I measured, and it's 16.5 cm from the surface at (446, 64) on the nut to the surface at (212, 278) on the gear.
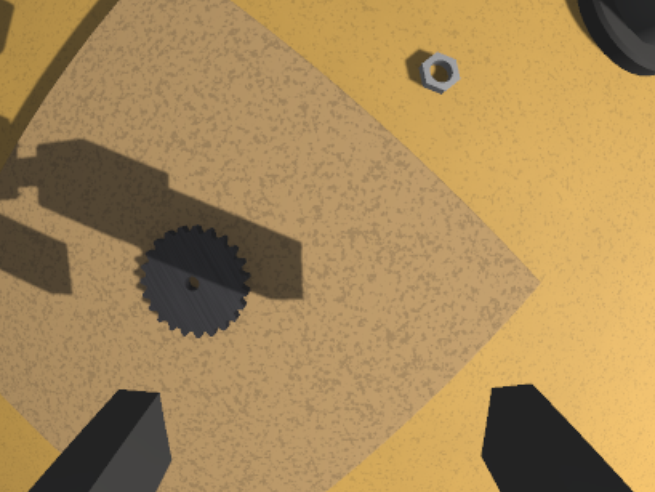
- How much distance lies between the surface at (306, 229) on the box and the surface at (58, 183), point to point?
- Straight line: 12.8 cm.
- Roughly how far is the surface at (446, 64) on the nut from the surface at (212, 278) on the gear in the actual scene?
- You said it's 16.5 cm.
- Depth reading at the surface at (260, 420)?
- That's 20.7 cm.
